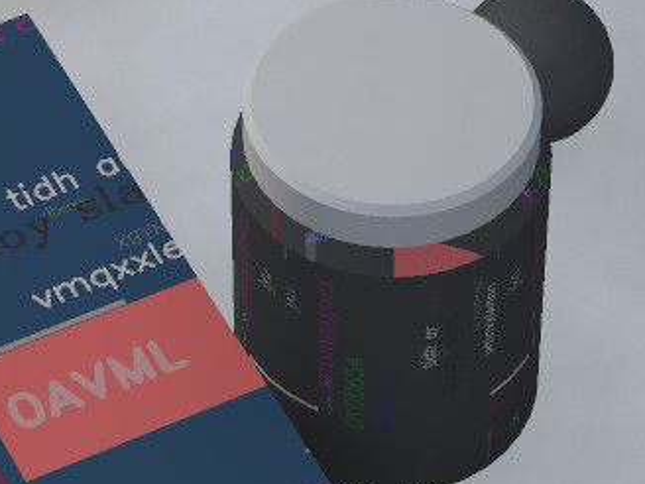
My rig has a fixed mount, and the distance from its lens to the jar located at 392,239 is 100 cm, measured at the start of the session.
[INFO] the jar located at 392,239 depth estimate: 100 cm
